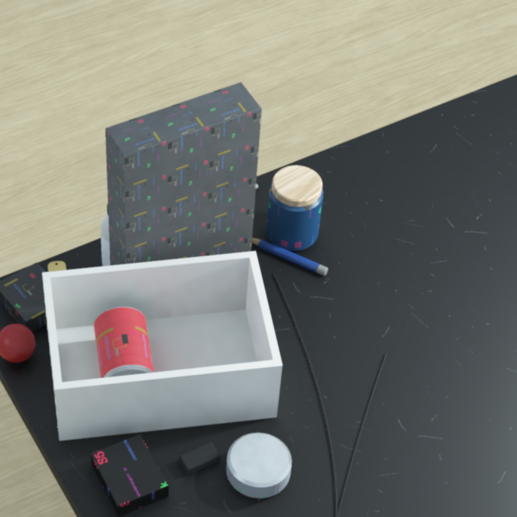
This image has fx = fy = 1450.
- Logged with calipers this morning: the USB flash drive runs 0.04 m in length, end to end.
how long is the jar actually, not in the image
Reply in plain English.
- 0.13 m or so.
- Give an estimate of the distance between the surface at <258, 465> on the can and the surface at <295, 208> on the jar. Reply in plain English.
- It's about 0.41 m.
